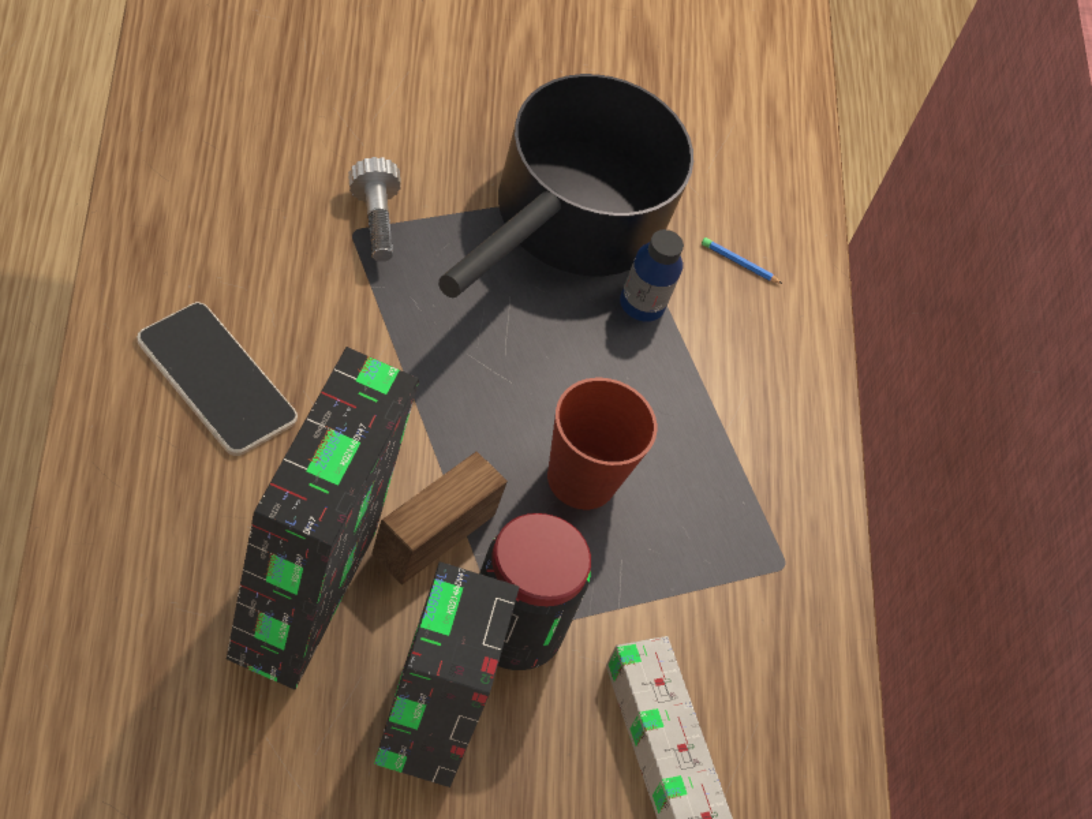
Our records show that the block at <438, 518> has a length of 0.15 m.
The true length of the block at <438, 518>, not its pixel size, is 0.15 m.
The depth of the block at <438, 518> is 2.13 m.
